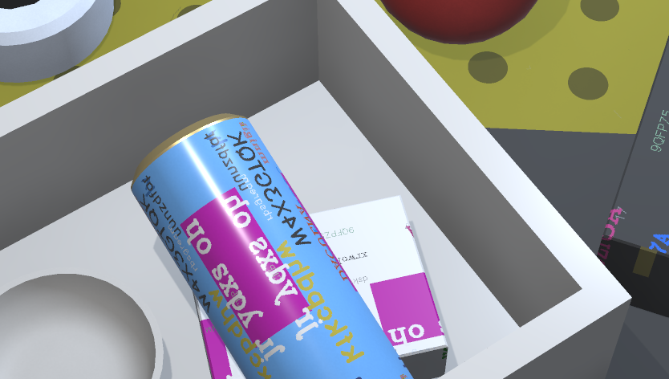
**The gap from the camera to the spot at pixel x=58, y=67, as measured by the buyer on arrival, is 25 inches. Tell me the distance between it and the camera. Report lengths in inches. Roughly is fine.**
25 inches

